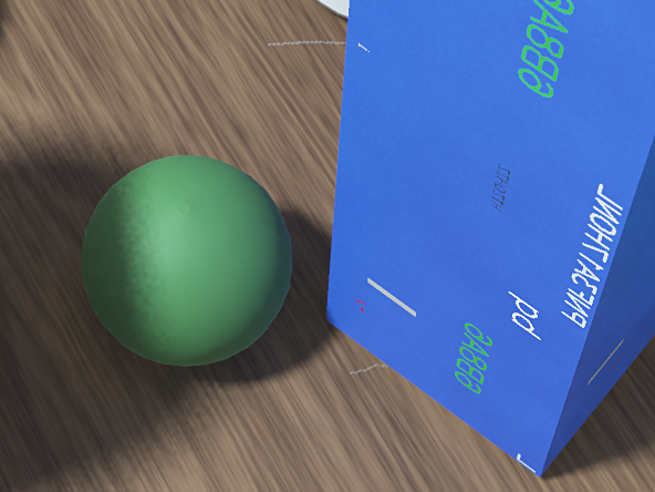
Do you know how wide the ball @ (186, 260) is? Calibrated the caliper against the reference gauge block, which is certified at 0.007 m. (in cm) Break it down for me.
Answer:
Depth ≈ 37.6 cm
Opposite edges: (82, 260), (291, 260)
Span in pixels = 291 − 82 = 209 px
Focal length ≈ 1990 px
Physical span = depth × span in pixels / focal length = 37.6 × 209 / 1990 = 3.9 cm
